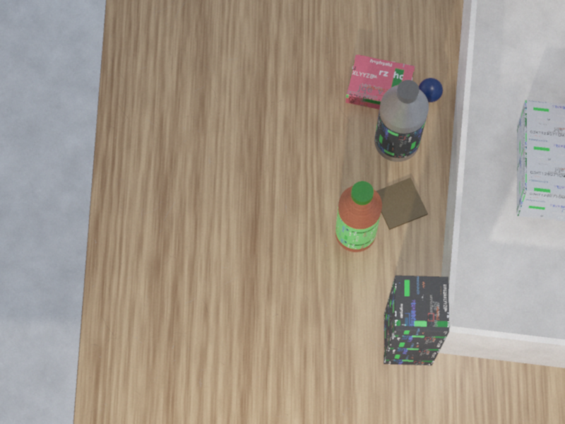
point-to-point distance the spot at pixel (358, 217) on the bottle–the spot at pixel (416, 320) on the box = 0.18 m.
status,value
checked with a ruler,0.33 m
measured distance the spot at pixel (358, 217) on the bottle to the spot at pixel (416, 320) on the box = 0.33 m.
